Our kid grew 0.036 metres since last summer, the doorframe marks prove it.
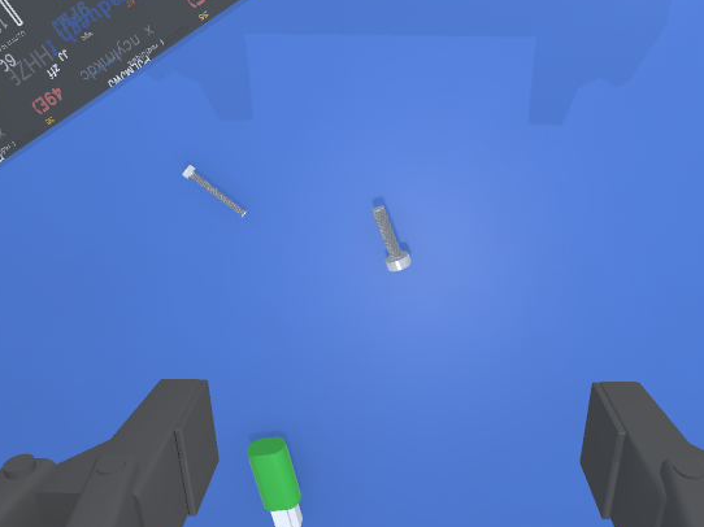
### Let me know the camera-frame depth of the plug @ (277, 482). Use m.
The camera sees the plug @ (277, 482) at a depth of 0.276 metres.

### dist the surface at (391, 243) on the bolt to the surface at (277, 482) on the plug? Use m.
The vector from the surface at (391, 243) on the bolt to the surface at (277, 482) on the plug has a length of 0.124 metres.

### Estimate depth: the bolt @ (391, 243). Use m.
In camera coordinates, the bolt @ (391, 243) has a depth of 0.234 metres.

